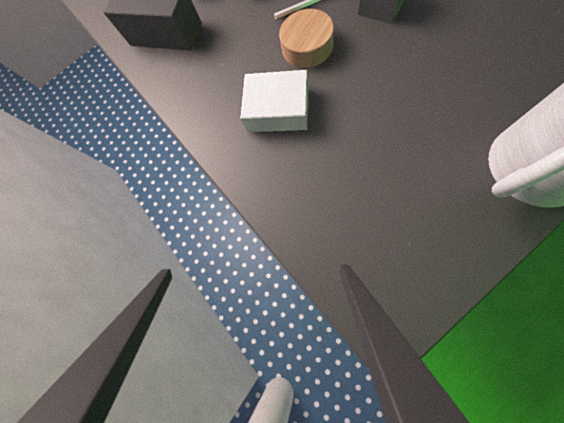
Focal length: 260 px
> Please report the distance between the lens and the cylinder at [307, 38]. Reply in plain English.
Close to 24.2 cm.
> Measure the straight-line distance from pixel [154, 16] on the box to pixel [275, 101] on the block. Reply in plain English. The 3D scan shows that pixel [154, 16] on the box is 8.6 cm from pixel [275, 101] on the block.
8.6 cm
